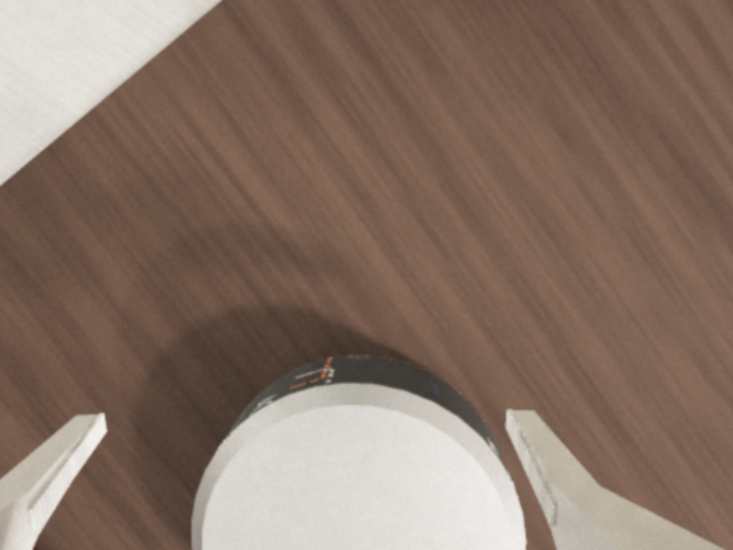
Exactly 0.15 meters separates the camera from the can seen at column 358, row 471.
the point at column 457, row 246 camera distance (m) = 0.18
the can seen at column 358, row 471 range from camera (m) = 0.15
